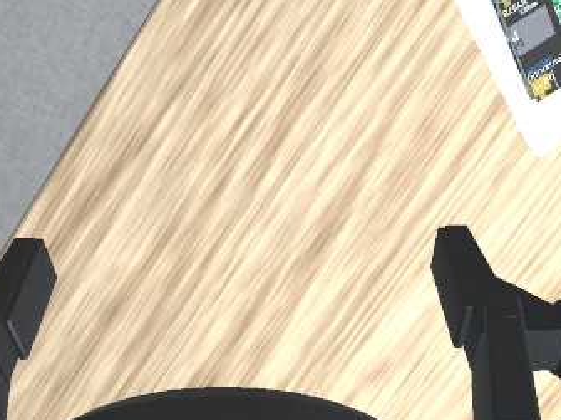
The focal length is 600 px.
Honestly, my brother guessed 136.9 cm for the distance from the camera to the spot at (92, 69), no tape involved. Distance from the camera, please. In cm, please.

125.1

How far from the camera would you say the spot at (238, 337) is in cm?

53.7

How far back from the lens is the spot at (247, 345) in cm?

54.2

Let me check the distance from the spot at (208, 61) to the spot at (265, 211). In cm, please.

13.3

